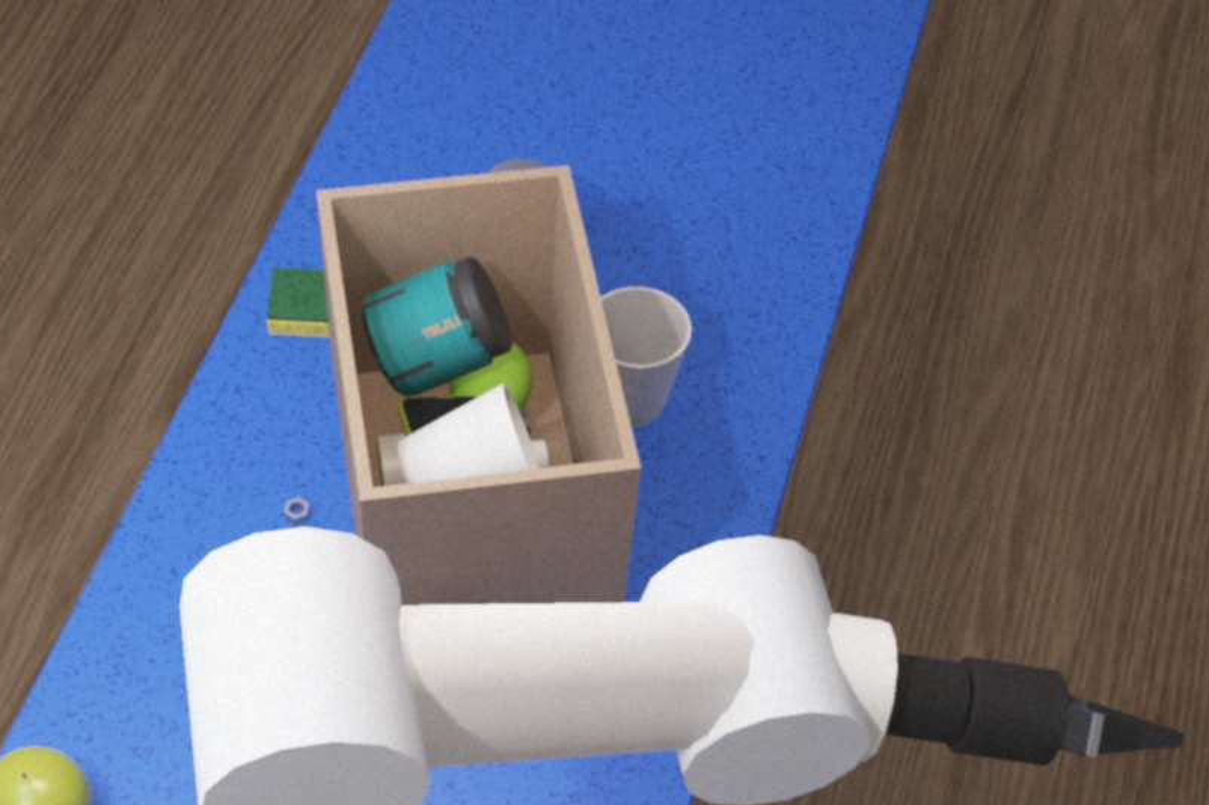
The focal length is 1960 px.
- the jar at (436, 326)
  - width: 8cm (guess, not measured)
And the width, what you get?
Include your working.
Distance ≈ 154.4 cm
Edges: (372, 354), (500, 299)
Apparent size = √((500 - 372)² + (354 - 299)²) = 139 px
Real size = distance × apparent size / focal length = 154.4 × 139 / 1960 = 10.9 cm
